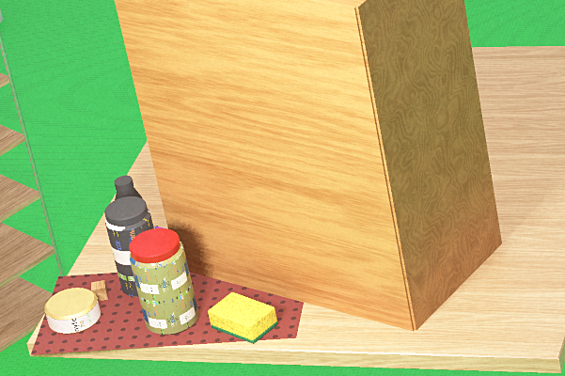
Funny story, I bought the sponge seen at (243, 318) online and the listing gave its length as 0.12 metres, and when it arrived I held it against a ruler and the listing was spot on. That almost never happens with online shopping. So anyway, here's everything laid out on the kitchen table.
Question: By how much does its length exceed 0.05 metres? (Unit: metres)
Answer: 0.07 metres

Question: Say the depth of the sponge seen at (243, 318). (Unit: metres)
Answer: 4.74 metres

